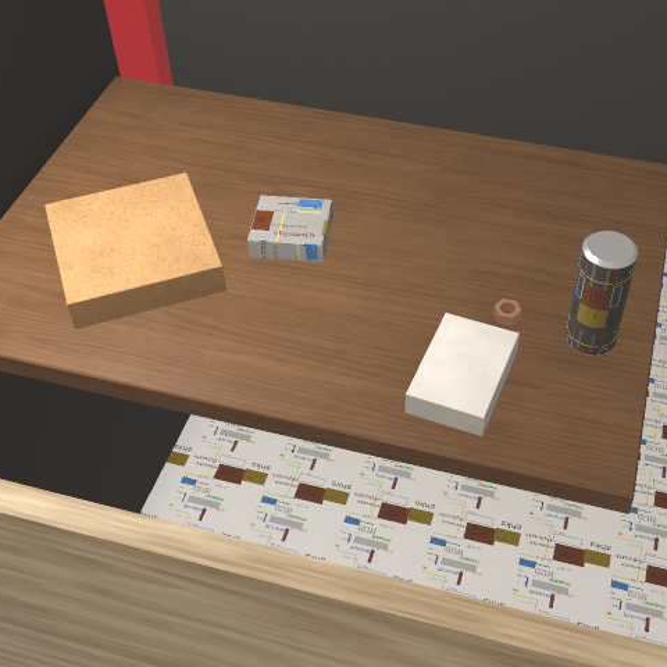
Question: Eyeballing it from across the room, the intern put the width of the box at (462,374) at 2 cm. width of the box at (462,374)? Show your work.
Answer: Depth ≈ 101.0 cm
Edge pixels: (424, 357), (501, 388)
Size in the image = √((501 − 424)² + (388 − 357)²) = 83 px
Focal length ≈ 1020 px
Physical size = depth × size in the image / focal length = 101.0 × 83 / 1020 = 8.2 cm
